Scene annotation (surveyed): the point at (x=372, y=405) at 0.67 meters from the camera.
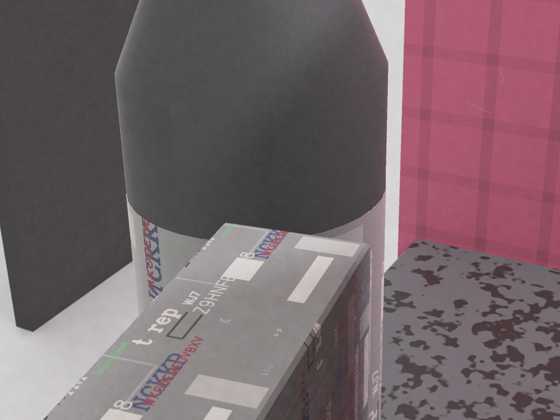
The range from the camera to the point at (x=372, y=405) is 0.67 meters.
